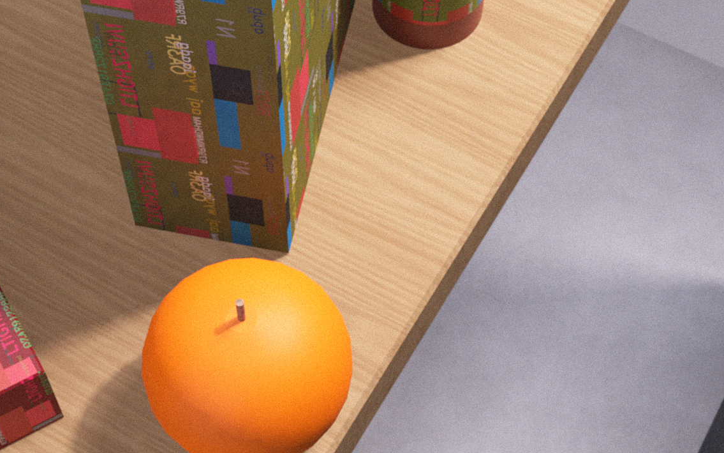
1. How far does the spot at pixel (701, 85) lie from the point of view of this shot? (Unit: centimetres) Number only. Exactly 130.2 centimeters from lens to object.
130.2
